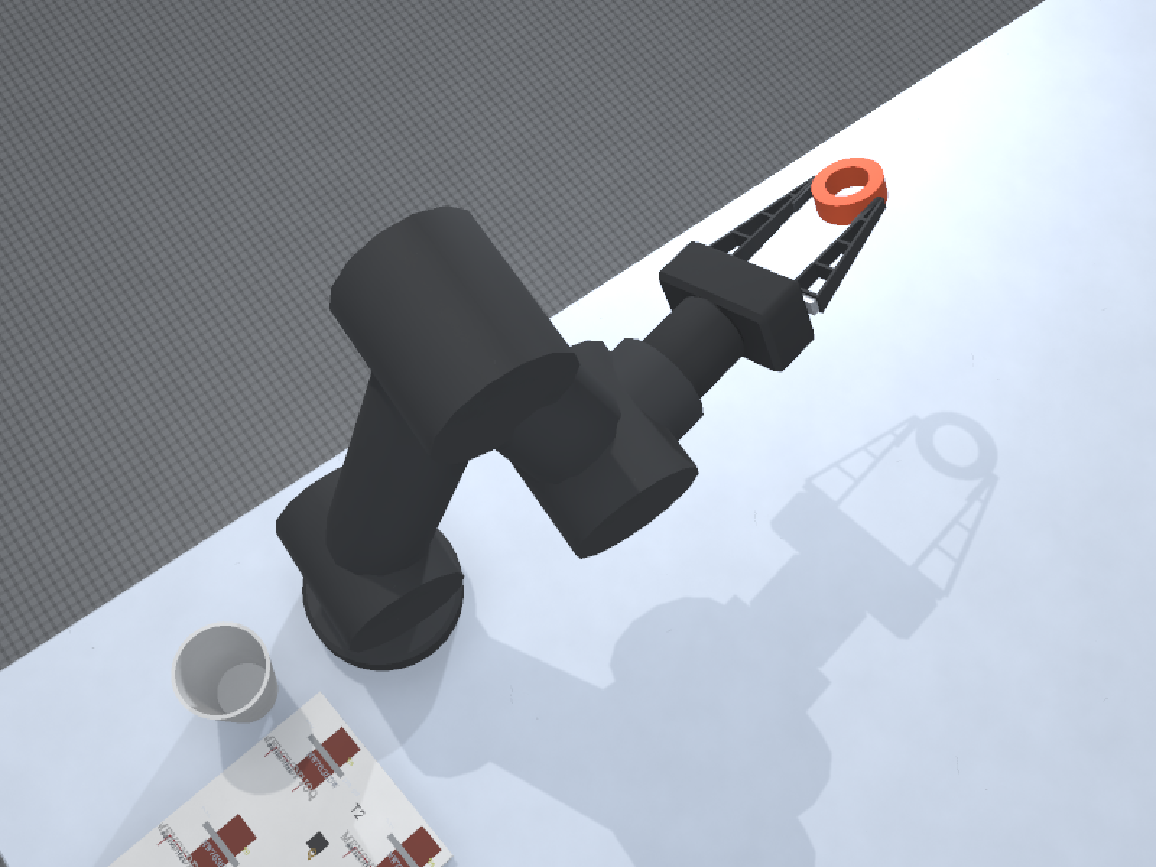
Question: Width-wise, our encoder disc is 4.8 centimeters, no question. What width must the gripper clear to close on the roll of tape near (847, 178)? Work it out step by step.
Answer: Distance from the camera ≈ 90.1 cm
Edges: (815, 200), (885, 181)
Size in the image = √((885 − 815)² + (200 − 181)²) = 73 px
Focal length ≈ 1260 px
Physical size = distance from the camera × size in the image / focal length = 90.1 × 73 / 1260 = 5.2 cm
